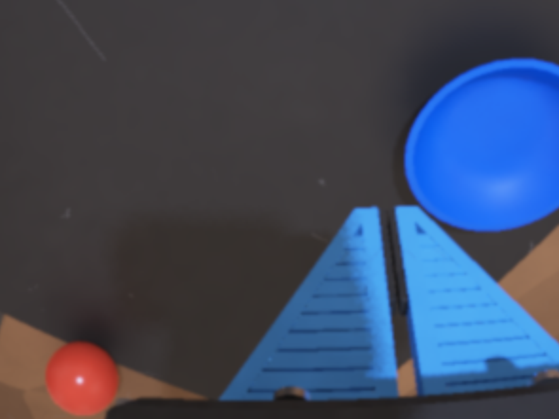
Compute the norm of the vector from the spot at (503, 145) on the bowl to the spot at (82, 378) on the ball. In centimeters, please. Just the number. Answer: 24.5
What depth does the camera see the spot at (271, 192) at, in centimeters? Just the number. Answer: 26.9
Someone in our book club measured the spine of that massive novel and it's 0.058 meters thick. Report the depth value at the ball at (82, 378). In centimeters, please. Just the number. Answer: 31.6
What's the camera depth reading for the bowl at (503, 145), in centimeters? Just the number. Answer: 24.3
